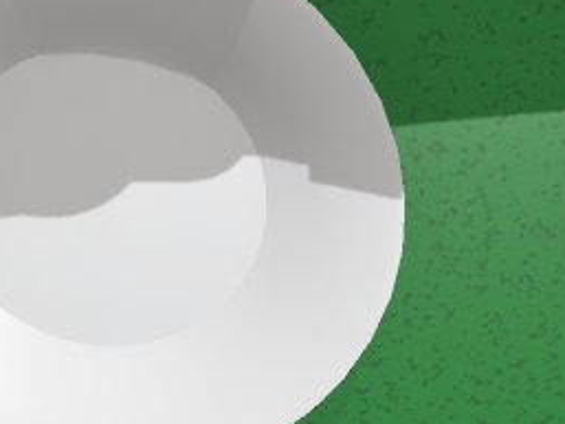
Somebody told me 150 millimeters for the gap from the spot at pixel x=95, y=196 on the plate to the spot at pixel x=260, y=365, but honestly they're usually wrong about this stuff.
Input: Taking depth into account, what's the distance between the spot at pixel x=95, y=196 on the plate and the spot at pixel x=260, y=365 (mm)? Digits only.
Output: 68
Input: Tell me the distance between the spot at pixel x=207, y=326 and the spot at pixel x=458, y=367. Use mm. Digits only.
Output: 77
